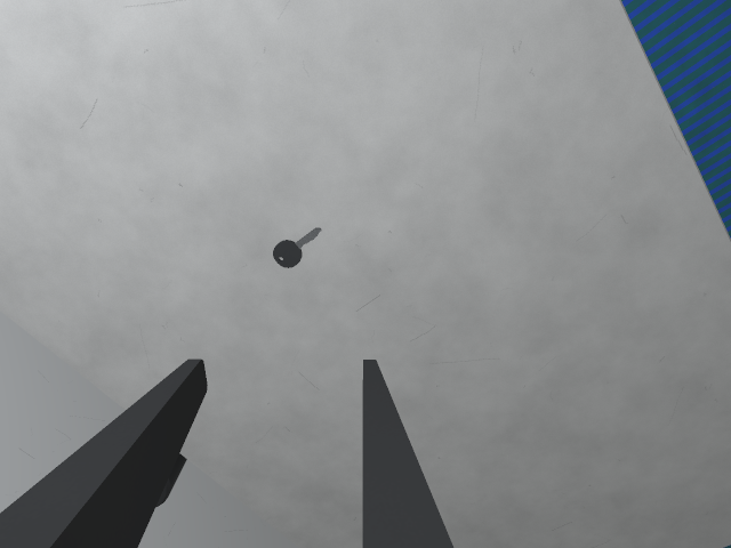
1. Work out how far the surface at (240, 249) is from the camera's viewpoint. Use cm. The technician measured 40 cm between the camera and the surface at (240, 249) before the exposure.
40 cm
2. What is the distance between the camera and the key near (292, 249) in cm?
About 39.5 cm
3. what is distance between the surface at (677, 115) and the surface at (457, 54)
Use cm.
About 133.2 cm
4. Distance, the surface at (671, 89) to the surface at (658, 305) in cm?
About 119.2 cm
